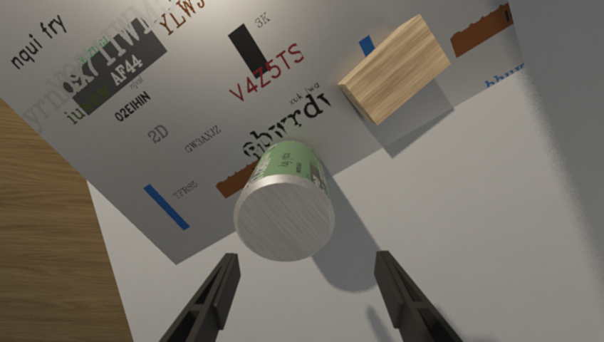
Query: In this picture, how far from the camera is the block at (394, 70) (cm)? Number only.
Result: 18.9
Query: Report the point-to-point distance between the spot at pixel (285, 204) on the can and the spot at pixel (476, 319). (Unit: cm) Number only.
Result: 40.3
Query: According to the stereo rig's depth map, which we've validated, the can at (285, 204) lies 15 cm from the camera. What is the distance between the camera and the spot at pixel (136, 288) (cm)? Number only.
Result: 31.7
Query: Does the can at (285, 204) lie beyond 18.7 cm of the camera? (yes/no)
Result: no
